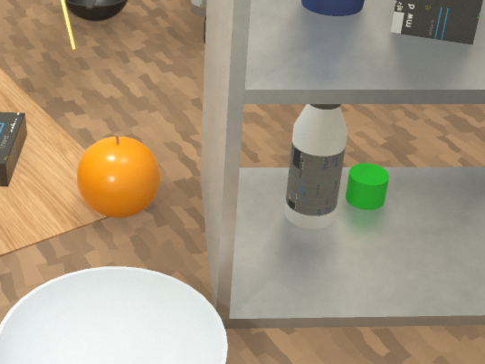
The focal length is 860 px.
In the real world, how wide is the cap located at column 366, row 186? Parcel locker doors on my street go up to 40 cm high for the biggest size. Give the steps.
Depth ≈ 81.5 cm
Edge pixels: (348, 183), (386, 189)
Span in pixels = √((386 − 348)² + (189 − 183)²) = 38 px
True span = depth × span in pixels ÷ focal length = 81.5 × 38 ÷ 860 = 3.6 cm
